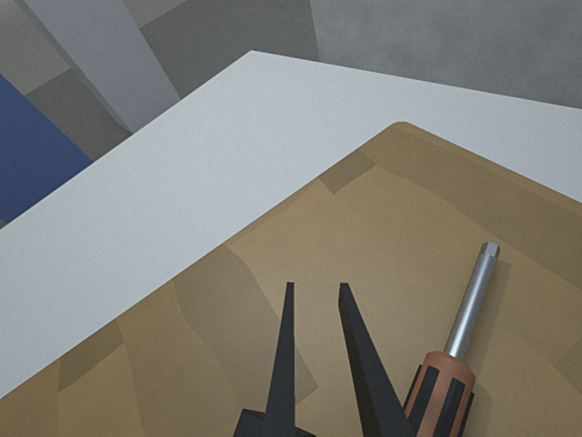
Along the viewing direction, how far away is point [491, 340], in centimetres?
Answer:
Its depth is about 16 centimeters.
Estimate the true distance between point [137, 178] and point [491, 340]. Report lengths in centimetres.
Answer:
About 36.2 centimeters apart.
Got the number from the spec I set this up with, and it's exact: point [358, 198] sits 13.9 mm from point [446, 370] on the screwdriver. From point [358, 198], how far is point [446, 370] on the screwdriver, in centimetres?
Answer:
I think there's been a mix-up: it looks like 13.9 centimeters, not 13.9 mm.
